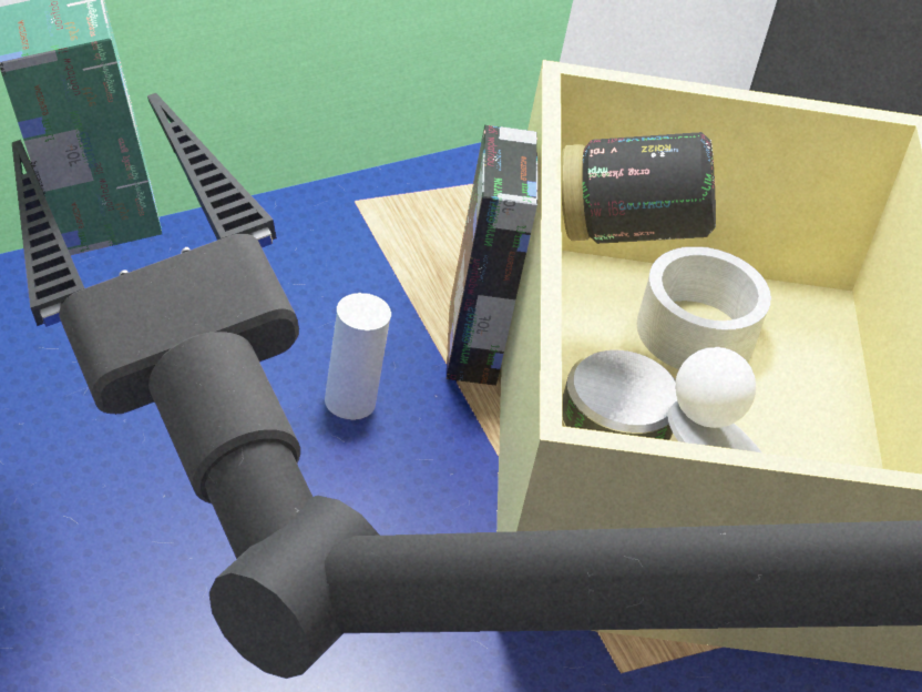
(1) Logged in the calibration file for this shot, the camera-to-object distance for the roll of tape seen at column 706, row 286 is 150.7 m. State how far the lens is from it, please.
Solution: I think there's been a mix-up: it looks like 150.7 cm, not 150.7 m.
